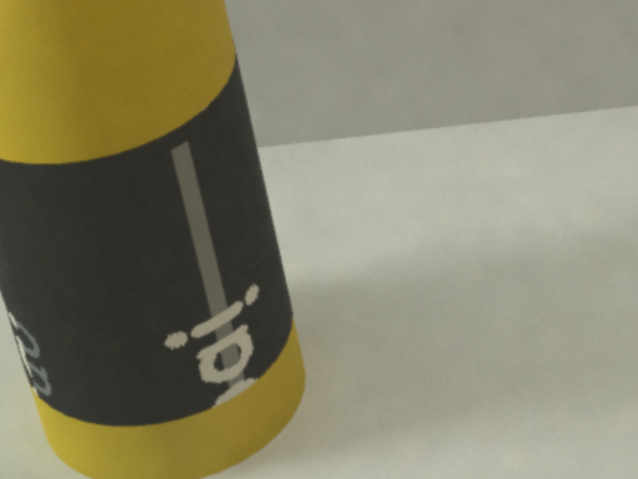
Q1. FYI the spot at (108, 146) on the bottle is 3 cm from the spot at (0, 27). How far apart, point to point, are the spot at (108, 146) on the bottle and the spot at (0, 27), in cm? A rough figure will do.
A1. 3 cm.

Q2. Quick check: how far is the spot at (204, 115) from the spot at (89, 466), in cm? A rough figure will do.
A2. 9 cm.

